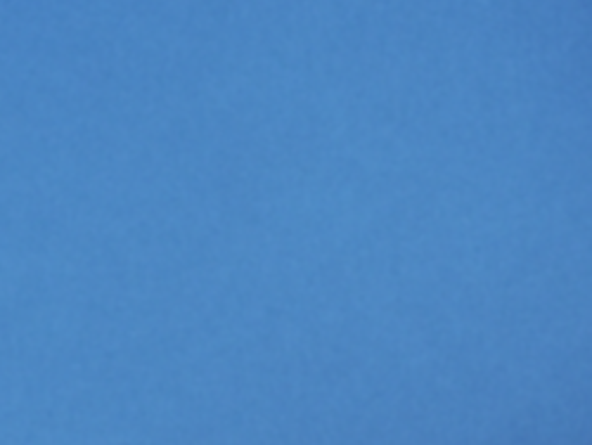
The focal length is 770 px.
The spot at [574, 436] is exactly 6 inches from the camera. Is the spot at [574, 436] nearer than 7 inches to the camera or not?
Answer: yep
